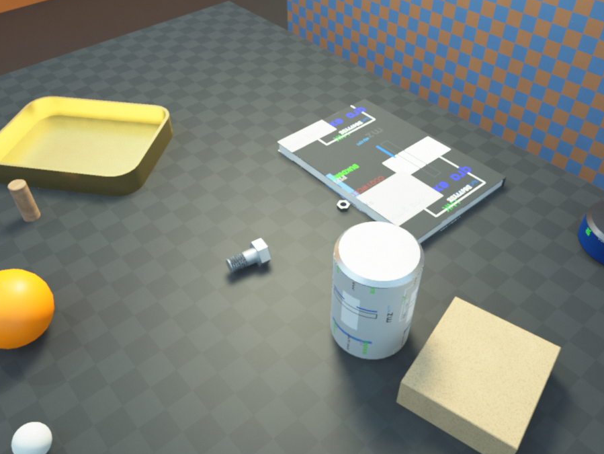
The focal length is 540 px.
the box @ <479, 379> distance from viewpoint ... 17.5 inches
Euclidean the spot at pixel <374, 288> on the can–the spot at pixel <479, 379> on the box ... 4.6 inches
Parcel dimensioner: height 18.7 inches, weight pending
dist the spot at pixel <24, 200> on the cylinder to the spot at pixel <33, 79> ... 14.1 inches
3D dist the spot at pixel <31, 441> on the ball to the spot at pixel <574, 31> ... 32.1 inches
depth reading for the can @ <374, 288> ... 16.7 inches
